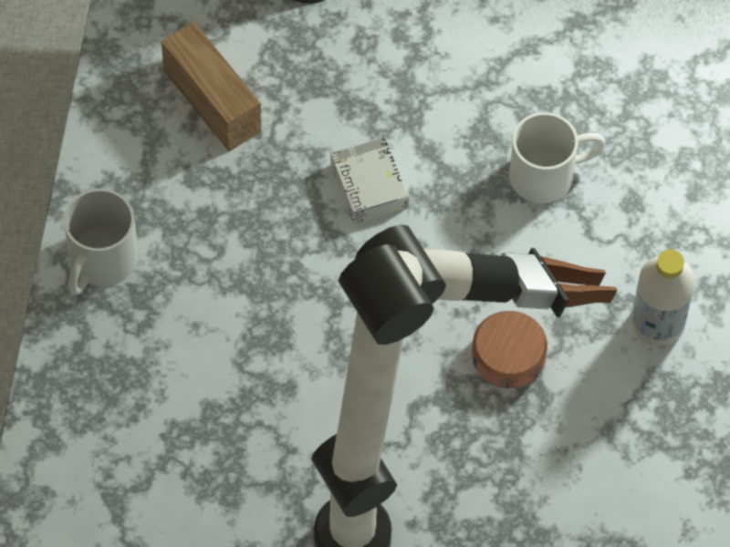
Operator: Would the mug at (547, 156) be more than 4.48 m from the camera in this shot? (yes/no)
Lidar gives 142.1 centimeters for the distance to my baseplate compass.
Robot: no
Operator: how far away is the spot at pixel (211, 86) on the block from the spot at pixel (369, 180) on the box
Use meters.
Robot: 0.21
